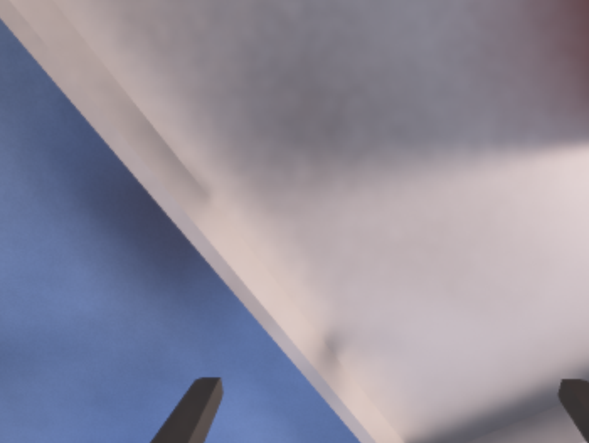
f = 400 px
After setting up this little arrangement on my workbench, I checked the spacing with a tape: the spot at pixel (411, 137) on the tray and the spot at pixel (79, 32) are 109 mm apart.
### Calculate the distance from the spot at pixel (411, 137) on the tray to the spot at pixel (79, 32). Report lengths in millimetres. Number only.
109

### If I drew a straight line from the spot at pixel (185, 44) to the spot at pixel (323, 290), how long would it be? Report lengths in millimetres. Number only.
95

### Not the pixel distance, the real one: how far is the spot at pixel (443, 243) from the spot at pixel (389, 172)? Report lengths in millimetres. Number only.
34

